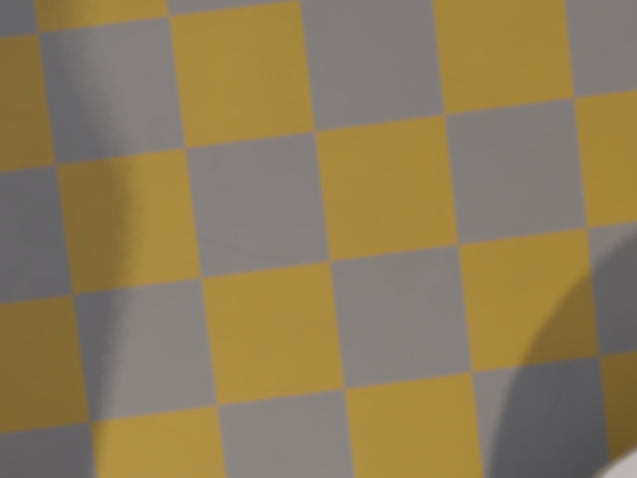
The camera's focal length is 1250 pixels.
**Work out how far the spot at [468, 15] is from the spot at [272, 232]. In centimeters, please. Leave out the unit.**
6.9

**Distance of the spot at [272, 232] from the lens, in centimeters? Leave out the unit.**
30.3

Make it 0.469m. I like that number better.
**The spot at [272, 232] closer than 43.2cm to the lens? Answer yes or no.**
Yes

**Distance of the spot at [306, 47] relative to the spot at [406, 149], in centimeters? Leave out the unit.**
3.4

